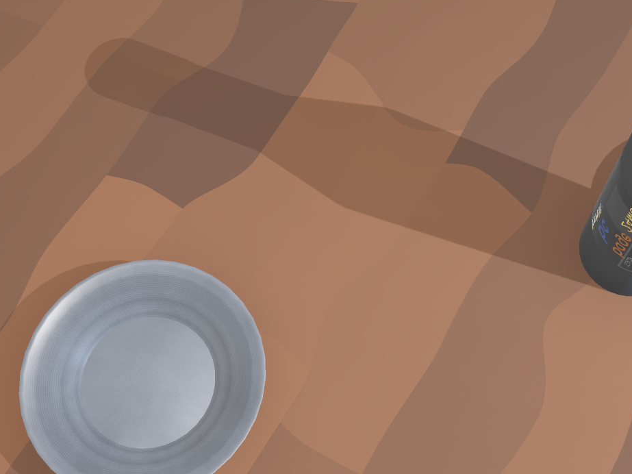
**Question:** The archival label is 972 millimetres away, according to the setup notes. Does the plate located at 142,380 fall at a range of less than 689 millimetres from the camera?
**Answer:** Yes

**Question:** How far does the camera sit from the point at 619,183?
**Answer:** ~513 millimetres

